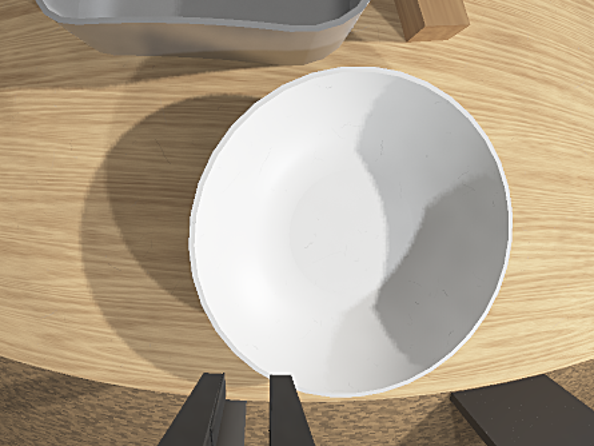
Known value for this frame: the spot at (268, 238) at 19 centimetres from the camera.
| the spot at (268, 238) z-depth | 19 centimetres |
